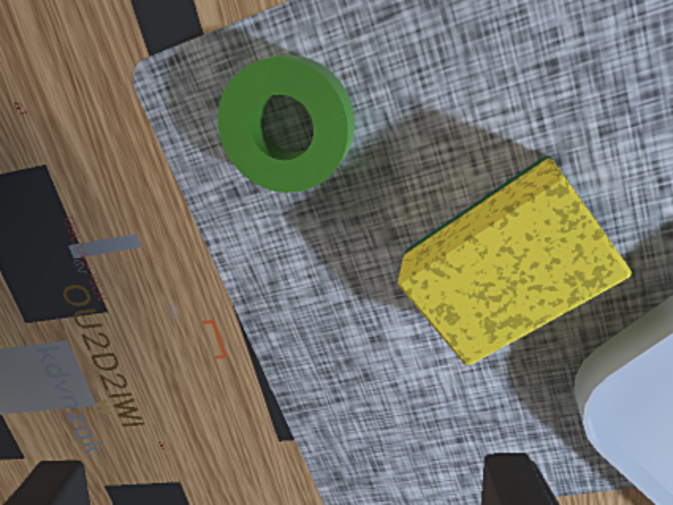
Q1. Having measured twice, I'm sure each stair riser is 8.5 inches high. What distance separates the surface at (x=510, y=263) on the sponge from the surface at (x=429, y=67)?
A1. 4 inches.

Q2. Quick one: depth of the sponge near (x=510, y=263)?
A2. 10 inches.

